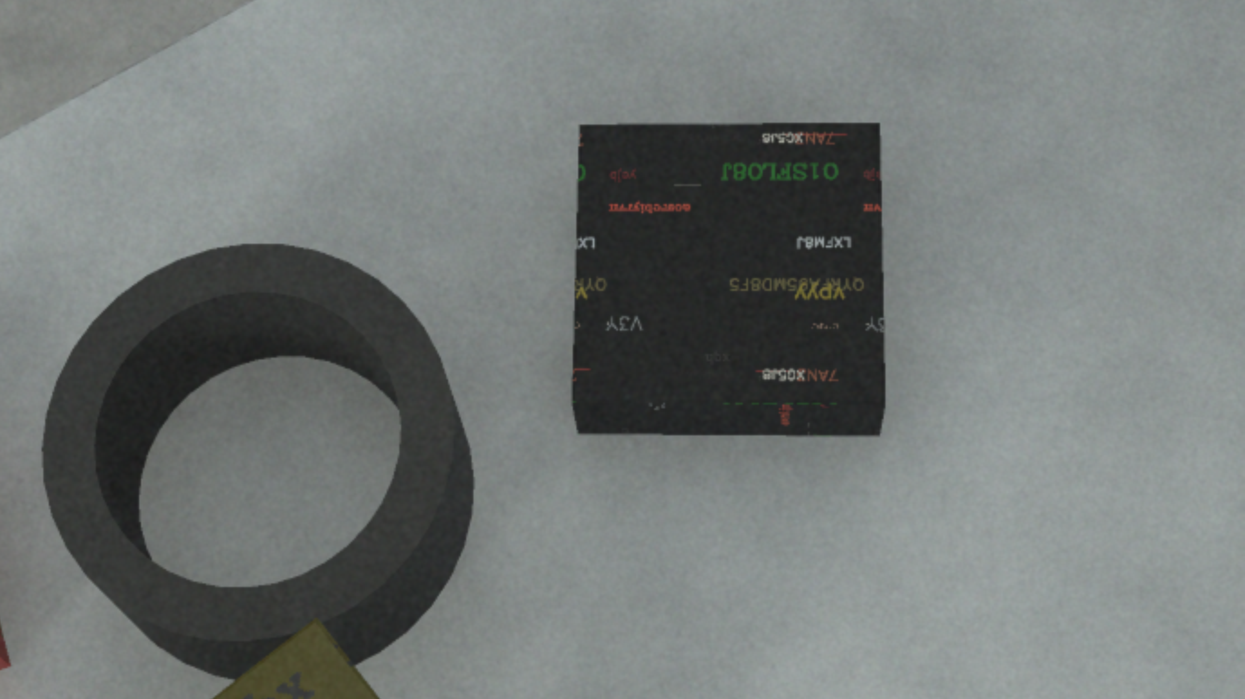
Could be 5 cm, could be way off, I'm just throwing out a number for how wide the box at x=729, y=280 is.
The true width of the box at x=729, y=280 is 8 cm.
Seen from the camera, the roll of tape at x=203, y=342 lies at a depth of 63 cm.
